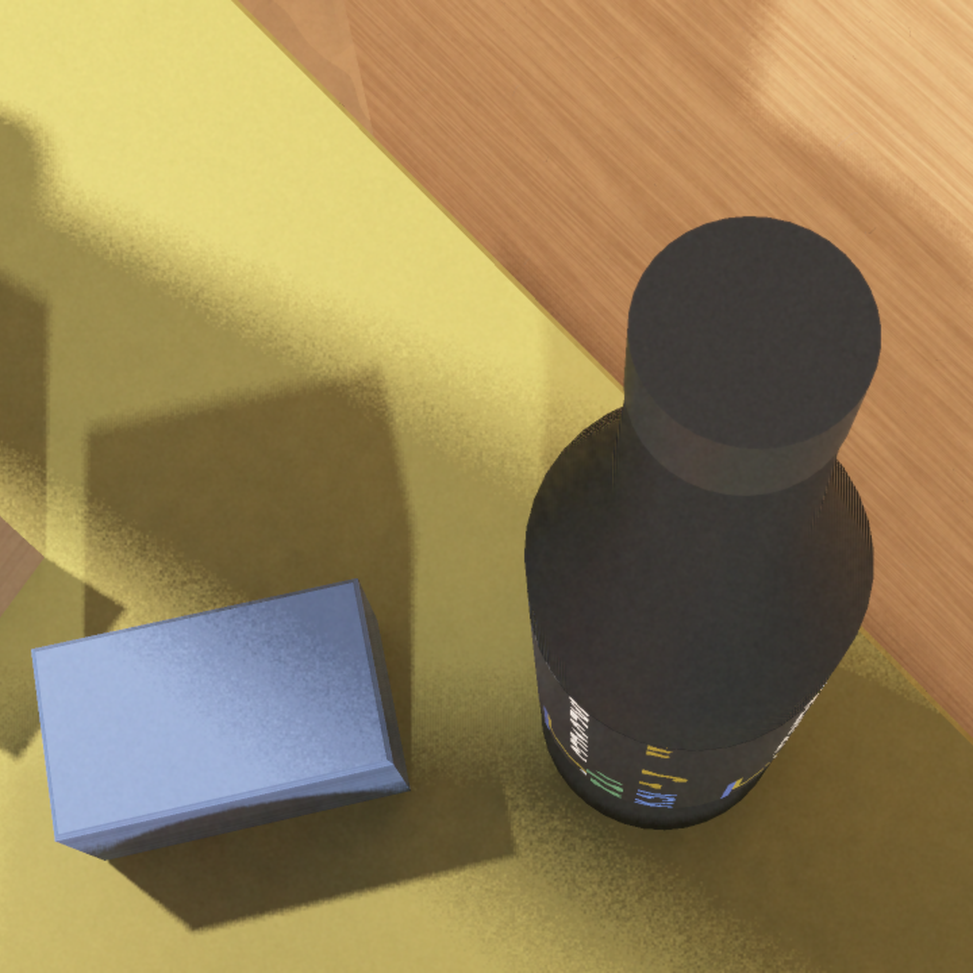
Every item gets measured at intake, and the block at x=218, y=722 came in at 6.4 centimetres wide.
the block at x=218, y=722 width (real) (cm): 6.4
